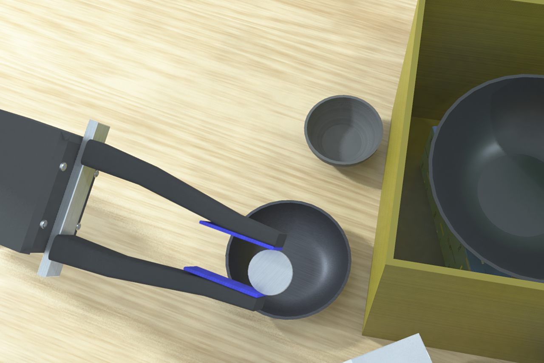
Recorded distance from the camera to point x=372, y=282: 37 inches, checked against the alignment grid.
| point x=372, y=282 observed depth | 37 inches |
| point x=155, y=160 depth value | 44.3 inches |
